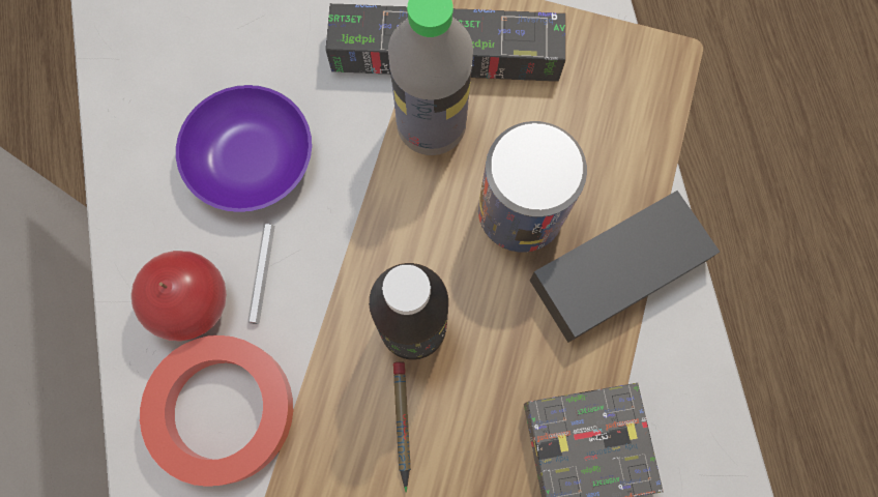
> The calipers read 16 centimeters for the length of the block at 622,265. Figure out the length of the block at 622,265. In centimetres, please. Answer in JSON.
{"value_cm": 16}
